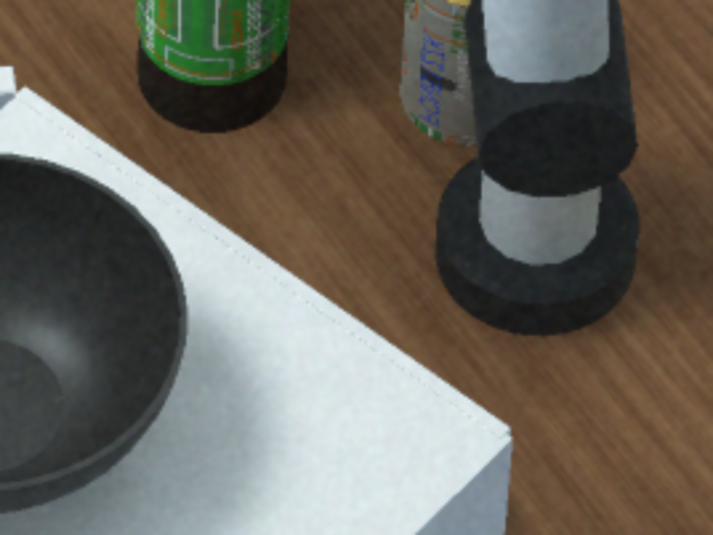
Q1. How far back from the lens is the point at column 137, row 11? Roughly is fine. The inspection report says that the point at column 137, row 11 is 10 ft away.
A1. 10 ft

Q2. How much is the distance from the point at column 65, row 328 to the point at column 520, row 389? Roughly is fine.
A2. about 2 ft

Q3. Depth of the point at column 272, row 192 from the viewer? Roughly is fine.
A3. about 10 ft

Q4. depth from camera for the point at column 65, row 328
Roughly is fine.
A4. about 8 ft

